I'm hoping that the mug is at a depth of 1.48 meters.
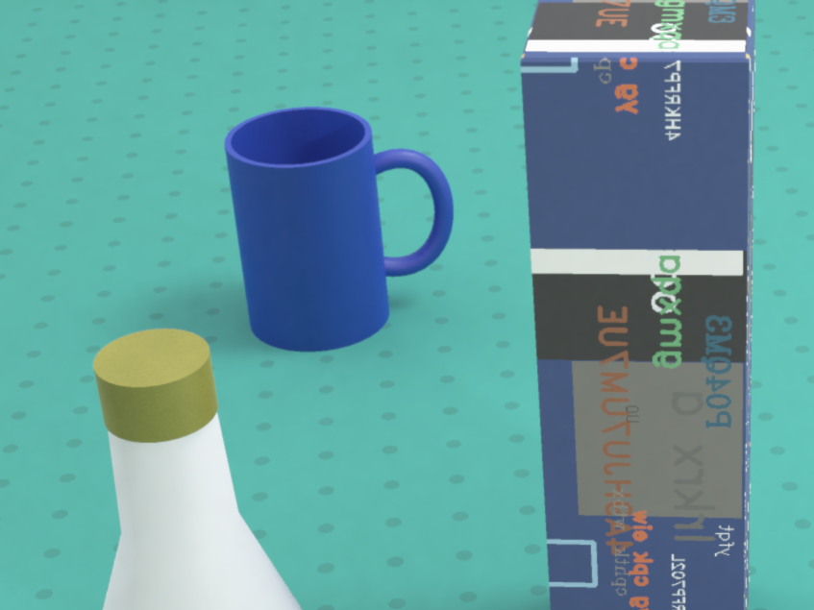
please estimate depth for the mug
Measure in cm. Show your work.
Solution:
Physical size ~ 10.6 cm
Edge pixels: (237, 239), (452, 208)
Apparent size = sqrt((452 - 237)**2 + (239 - 208)**2) = 217 px
Focal length ~ 2000 px
Distance = focal length * physical size / apparent size = 2000 * 10.6 / 217 = 97.7 cm
